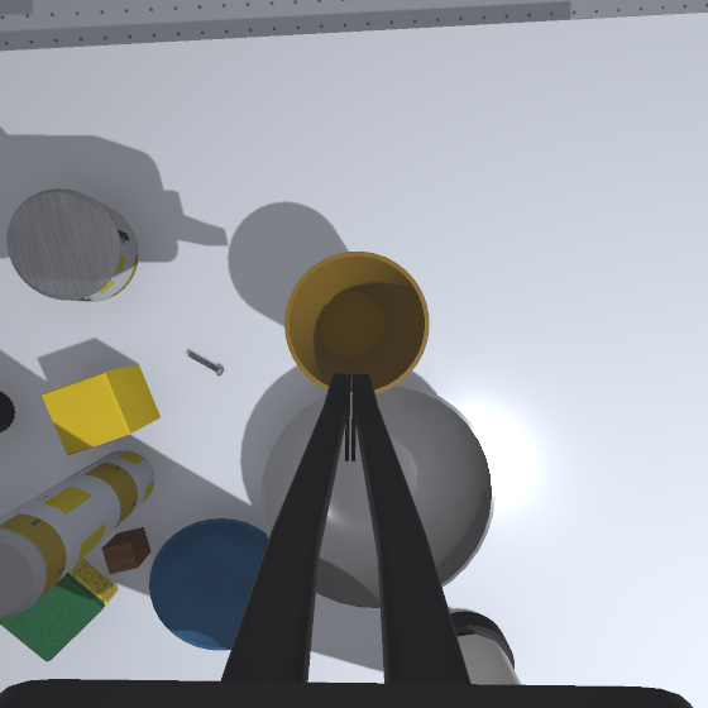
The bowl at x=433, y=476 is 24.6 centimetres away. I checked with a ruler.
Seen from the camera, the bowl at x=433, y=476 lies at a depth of 24.6 centimetres.
